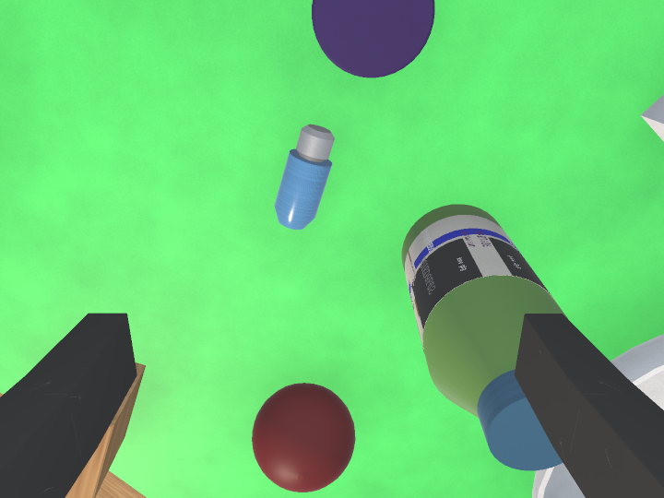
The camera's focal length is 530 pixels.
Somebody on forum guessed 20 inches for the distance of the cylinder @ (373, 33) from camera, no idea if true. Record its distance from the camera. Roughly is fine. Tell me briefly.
8 inches or so.
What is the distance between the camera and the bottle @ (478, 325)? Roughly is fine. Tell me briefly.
About 7 inches from the camera.
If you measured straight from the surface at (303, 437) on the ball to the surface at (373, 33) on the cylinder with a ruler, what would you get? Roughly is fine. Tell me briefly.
It's about 8 inches.
